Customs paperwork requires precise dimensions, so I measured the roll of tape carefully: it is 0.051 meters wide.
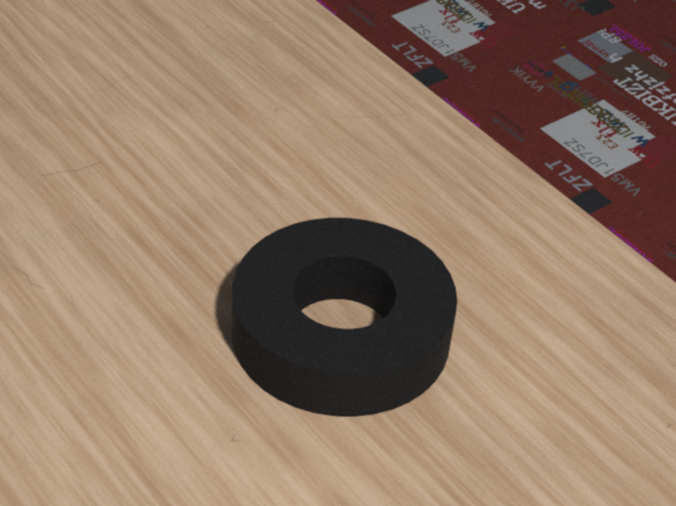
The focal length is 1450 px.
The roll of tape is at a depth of 0.327 meters.
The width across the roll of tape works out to 0.051 meters.
